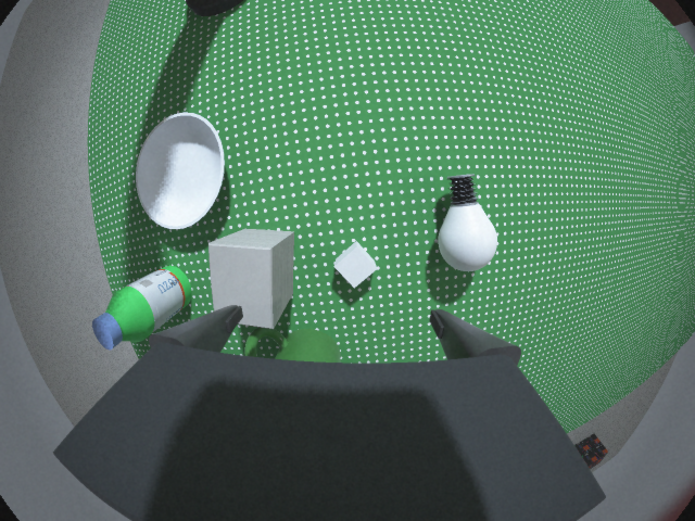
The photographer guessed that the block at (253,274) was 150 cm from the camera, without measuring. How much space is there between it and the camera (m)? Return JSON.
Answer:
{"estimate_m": 0.176}
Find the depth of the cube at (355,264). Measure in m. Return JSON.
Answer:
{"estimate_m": 0.223}
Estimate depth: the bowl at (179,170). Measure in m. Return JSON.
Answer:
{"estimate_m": 0.223}
